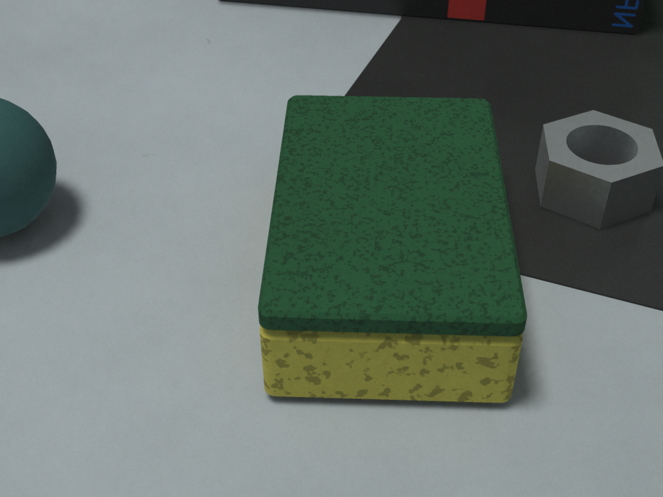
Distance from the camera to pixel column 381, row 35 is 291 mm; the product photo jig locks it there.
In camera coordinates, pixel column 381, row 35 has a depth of 291 mm.
